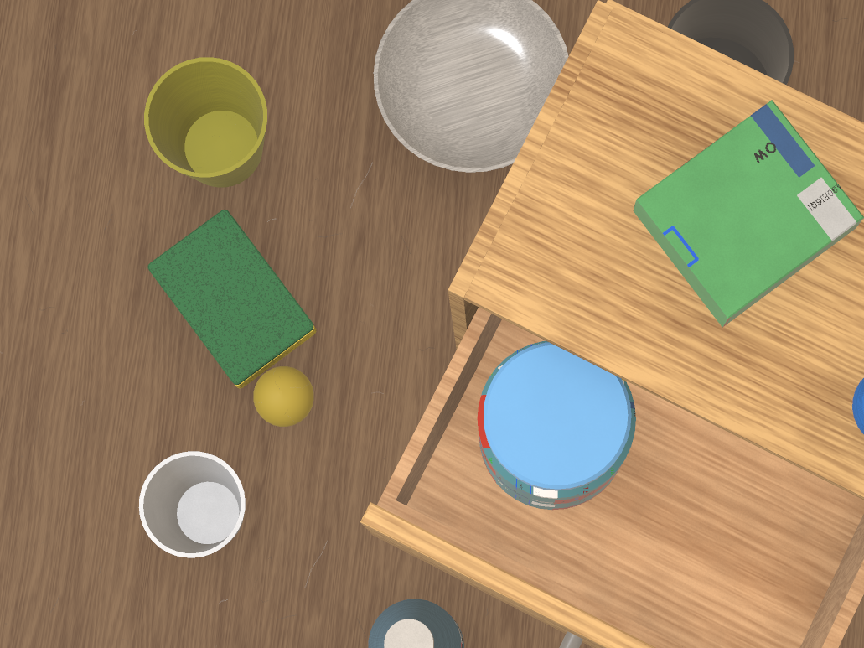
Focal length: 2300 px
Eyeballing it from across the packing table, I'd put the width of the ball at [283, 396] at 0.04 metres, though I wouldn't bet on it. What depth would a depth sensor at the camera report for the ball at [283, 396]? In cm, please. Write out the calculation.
Physical span ≈ 4.2 cm
Edges: (262, 417), (304, 375)
Span in the image = sqrt((304 - 262)^2 + (417 - 375)^2) = 59 px
Distance = focal length * physical span / span in the image = 2300 * 4.2 / 59 = 163.7 cm
